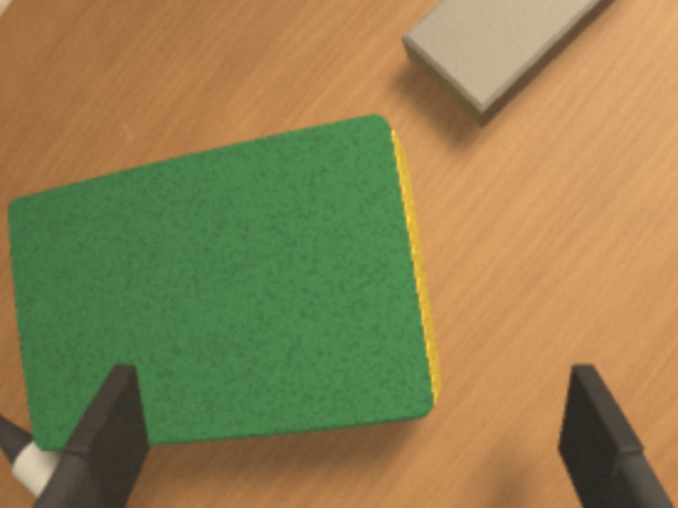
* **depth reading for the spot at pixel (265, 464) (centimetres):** 18.5
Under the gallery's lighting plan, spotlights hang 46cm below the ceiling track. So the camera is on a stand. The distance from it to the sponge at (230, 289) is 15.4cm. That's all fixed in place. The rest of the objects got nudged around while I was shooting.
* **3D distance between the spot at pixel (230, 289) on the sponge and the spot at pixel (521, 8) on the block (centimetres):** 10
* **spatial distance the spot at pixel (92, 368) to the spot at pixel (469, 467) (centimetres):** 10.1
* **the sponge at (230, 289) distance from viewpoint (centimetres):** 15.4
